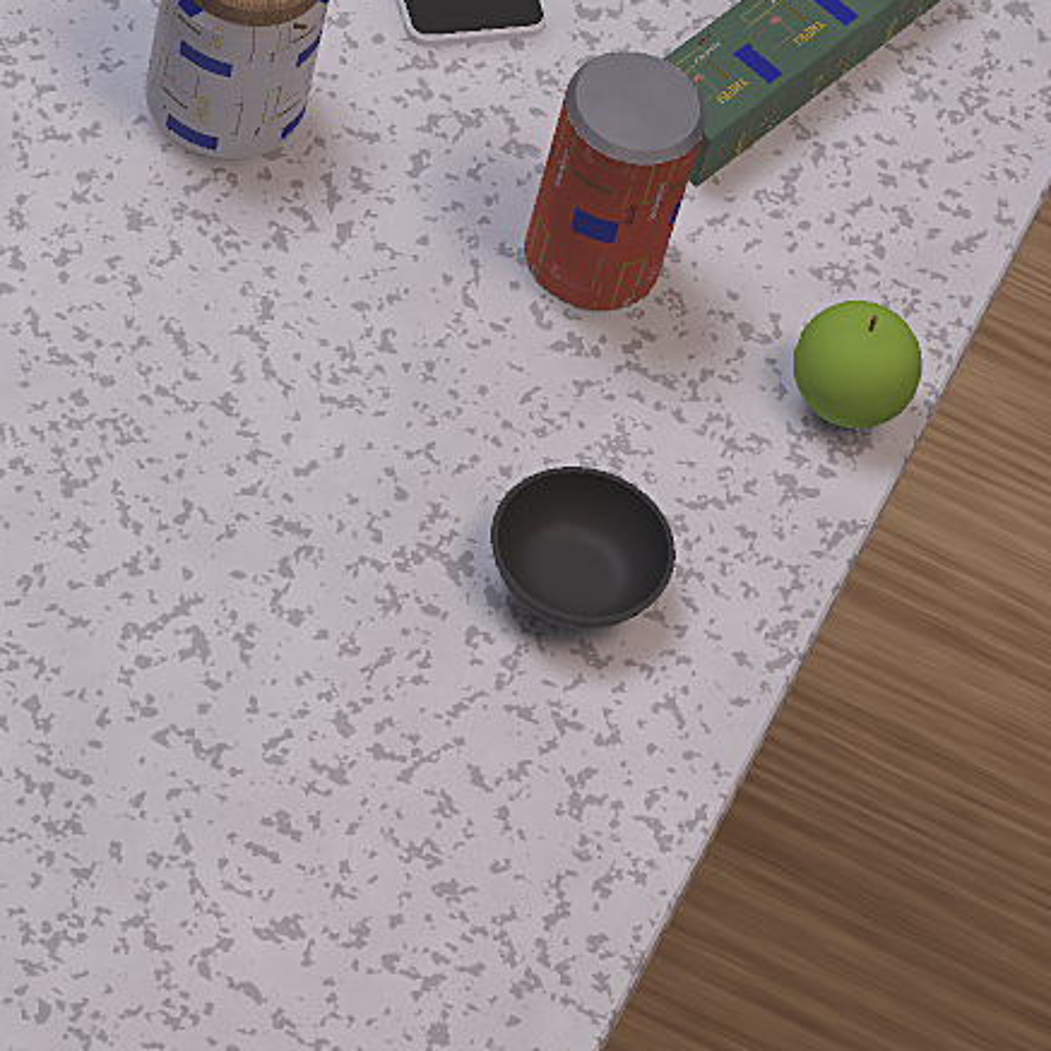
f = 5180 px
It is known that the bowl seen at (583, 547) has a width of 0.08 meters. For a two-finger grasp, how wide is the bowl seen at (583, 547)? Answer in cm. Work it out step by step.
True span = 8.0 cm, as given
Answer: 8.0 cm
